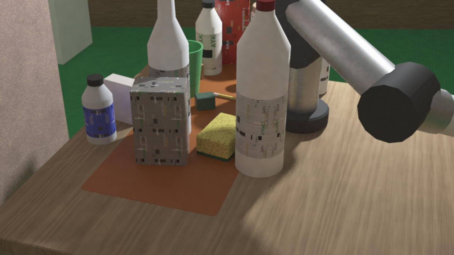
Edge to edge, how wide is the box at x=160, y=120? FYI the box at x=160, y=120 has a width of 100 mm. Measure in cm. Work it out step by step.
Physical size ≈ 10.0 cm (given)
There's nothing to calculate: the width is 10.0 cm.
